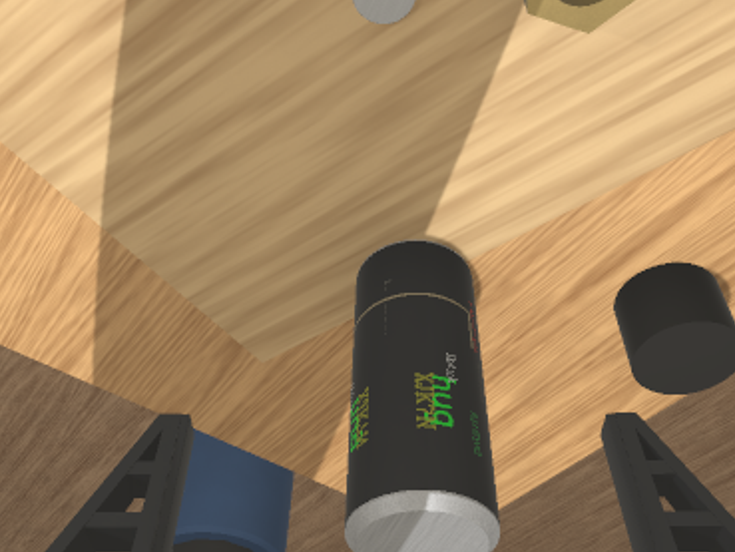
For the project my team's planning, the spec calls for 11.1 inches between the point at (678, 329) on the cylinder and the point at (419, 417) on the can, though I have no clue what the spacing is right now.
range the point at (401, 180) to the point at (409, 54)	2.2 inches
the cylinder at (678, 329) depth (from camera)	13.2 inches
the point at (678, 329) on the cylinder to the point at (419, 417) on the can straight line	5.1 inches
